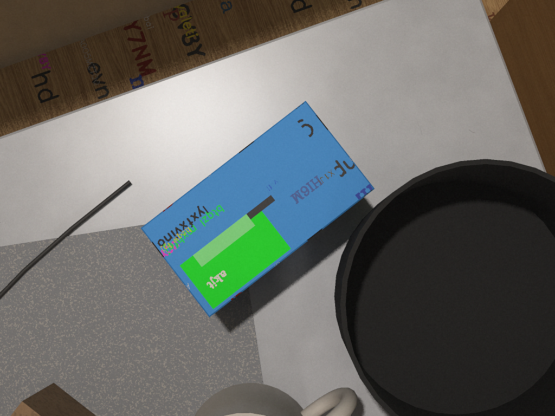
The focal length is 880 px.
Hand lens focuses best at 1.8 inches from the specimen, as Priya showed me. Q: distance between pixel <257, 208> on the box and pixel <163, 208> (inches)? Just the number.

3.9

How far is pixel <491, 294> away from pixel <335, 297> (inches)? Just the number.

4.3

